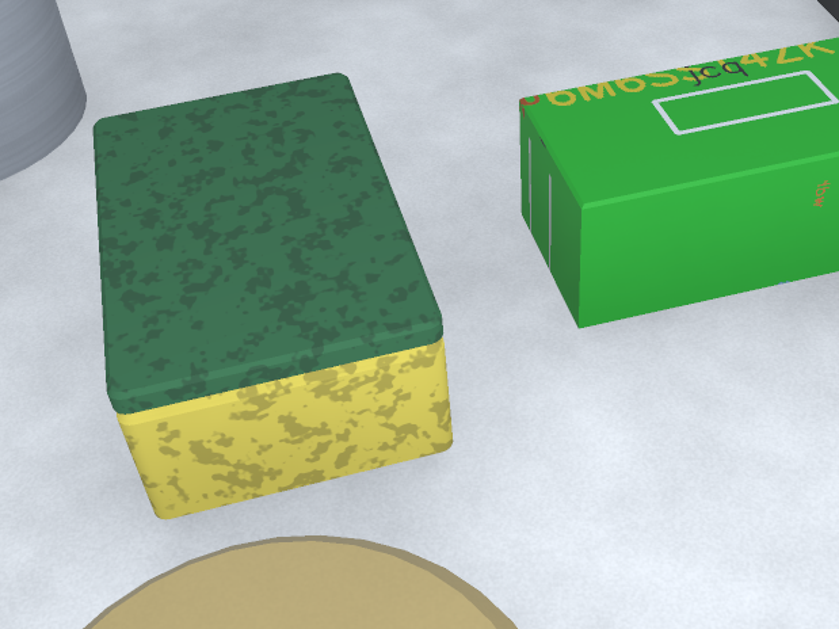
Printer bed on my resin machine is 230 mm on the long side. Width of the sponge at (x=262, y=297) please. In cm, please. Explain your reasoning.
Depth: about 22.0 cm
Edges: (103, 326), (415, 249)
Size in pixels = sqrt((415 - 103)^2 + (326 - 249)^2) = 321 px
Focal length: about 1110 px
Real size = depth * size in pixels / focal length = 22.0 * 321 / 1110 = 6.4 cm
